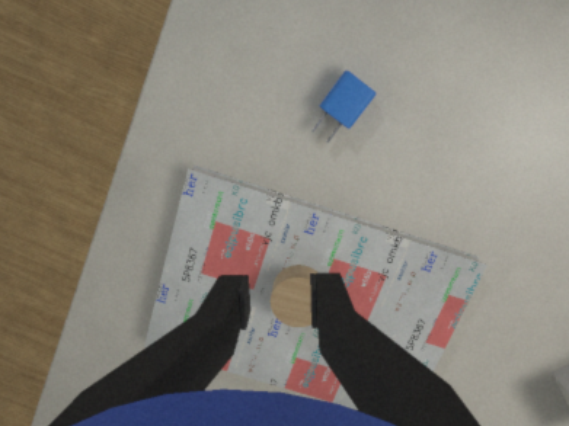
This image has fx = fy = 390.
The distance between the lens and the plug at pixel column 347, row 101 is 25.6 centimeters.
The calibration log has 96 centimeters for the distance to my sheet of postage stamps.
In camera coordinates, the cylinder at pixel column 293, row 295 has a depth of 28.2 centimeters.
